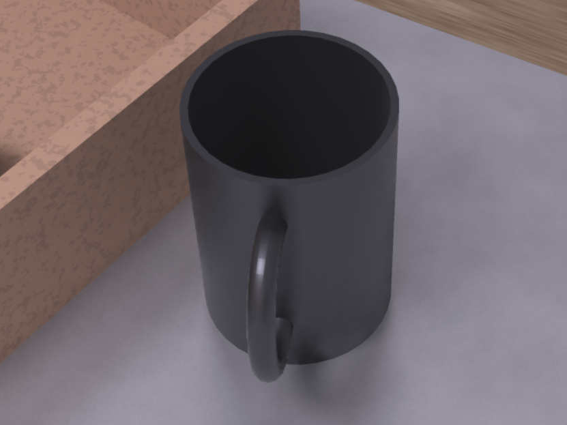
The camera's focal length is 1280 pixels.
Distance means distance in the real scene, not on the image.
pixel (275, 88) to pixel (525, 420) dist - 15.9 centimeters
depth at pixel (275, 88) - 49.1 centimeters
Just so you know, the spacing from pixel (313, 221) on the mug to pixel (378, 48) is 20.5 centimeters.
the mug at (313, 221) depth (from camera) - 43.9 centimeters
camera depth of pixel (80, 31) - 63.5 centimeters
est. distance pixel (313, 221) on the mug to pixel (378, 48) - 20.5 centimeters
